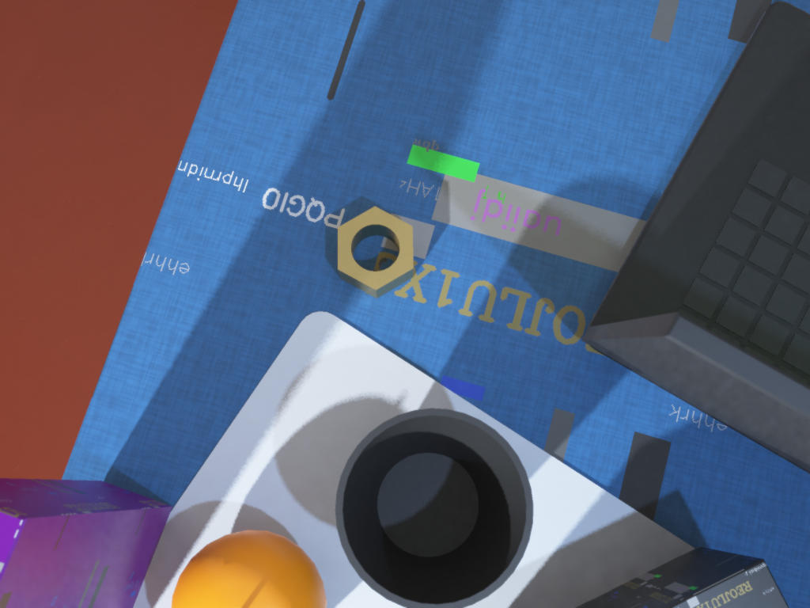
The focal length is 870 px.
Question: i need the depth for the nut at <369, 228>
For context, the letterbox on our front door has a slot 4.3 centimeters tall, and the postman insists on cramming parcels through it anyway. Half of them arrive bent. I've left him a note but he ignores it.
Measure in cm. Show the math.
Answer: Actual span ≈ 3.8 cm
Endpoints: (338, 252), (412, 252)
Apparent span = 412 − 338 = 74 px
Distance = focal length × actual span / apparent span = 870 × 3.8 / 74 = 44.7 cm
